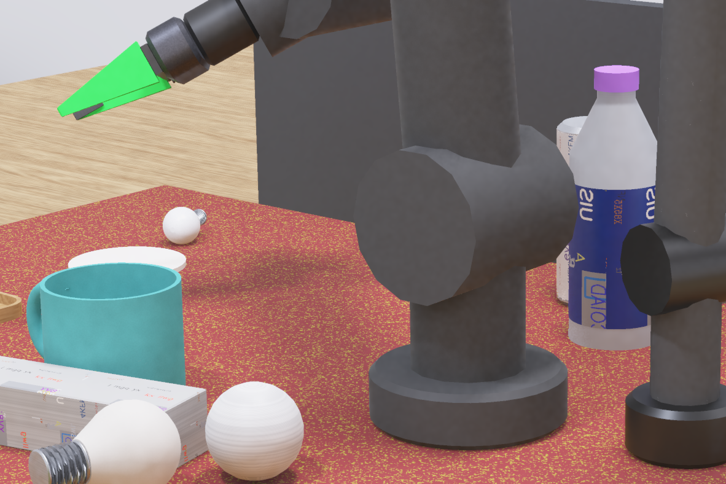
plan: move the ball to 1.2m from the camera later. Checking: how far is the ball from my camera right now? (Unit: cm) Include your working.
Physical size ~ 5.6 cm
Opposite edges: (210, 409), (298, 453)
Size in the image = sqrt((298 - 210)**2 + (453 - 409)**2) = 98 px
Focal length ~ 2170 px
Depth = focal length * physical size / size in the image = 2170 * 5.6 / 98 = 124.0 cm
